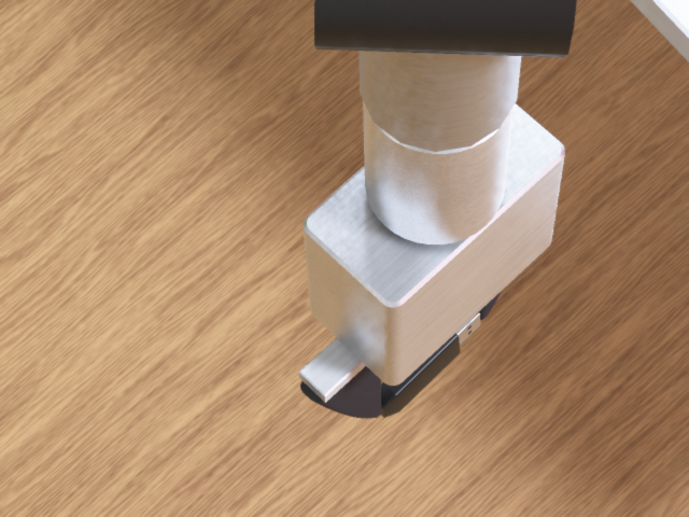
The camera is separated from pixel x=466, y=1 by 512 mm.
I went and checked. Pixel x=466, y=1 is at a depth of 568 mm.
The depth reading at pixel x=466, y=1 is 568 mm.
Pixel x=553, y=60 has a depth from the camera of 1917 mm.
